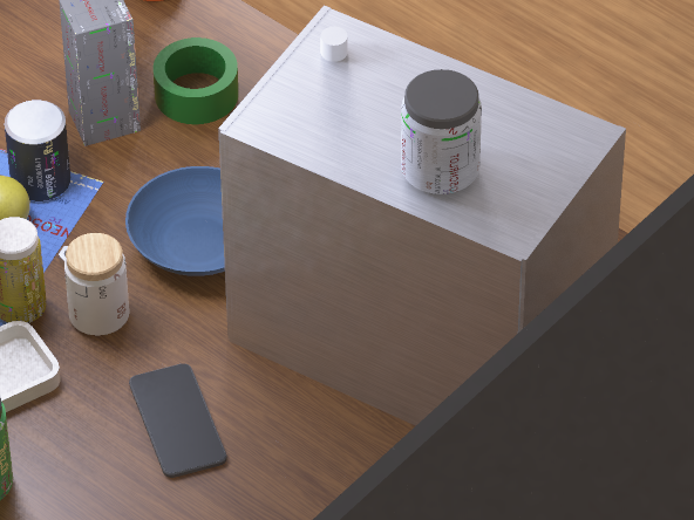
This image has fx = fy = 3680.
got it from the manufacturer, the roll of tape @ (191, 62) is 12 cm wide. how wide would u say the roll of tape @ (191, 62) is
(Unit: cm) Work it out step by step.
Physical size = 12.0 cm (from the question)
So the width is 12.0 cm.
